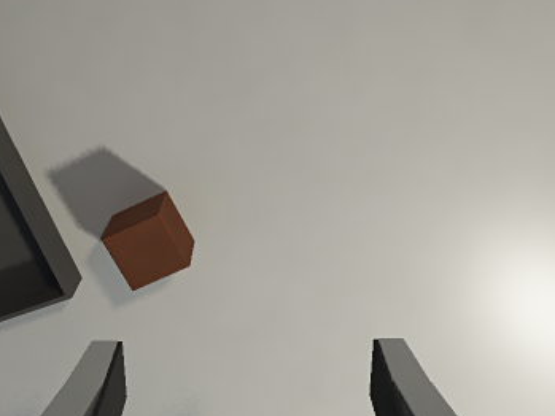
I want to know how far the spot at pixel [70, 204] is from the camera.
29.3 cm.
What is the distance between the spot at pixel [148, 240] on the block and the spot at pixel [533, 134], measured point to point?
17.7 cm.
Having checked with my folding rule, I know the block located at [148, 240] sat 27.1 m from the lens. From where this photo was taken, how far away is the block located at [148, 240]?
It looks closer to 27.1 cm, so I'd double-check that 27.1 m.
